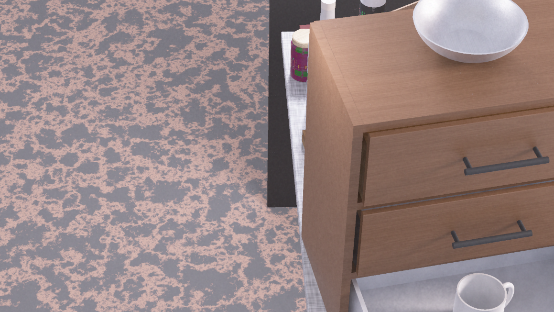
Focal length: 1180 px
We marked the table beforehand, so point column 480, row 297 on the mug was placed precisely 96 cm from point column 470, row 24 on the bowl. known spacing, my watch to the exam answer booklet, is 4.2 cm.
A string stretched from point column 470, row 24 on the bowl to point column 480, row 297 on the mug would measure 96 cm.
